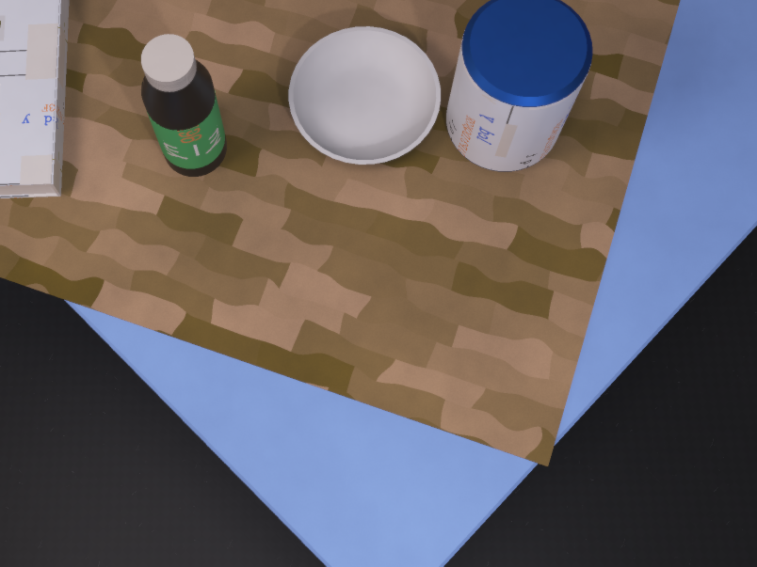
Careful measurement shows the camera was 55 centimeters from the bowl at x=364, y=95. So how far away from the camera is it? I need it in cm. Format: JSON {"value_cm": 55}
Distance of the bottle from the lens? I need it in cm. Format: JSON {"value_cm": 47.7}
